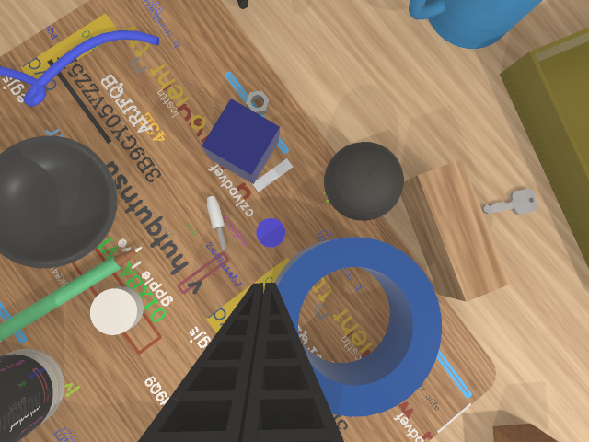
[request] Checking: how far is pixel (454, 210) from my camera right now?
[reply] 10.4 inches
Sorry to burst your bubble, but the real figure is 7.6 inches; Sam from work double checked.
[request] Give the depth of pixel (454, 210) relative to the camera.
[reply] 7.6 inches
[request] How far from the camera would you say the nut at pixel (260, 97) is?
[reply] 8.6 inches
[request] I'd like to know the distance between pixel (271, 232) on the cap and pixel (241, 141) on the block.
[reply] 1.9 inches
